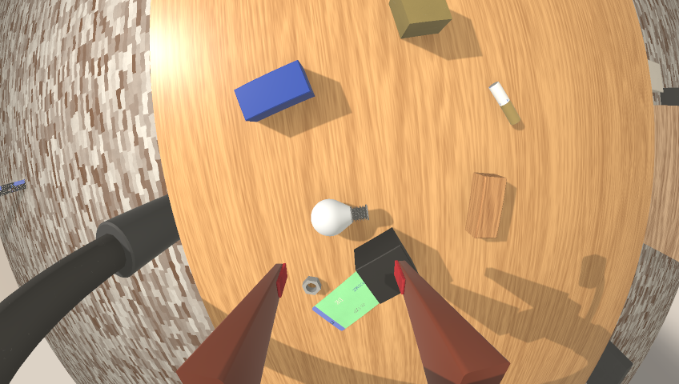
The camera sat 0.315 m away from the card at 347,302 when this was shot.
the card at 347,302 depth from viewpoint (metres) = 0.315
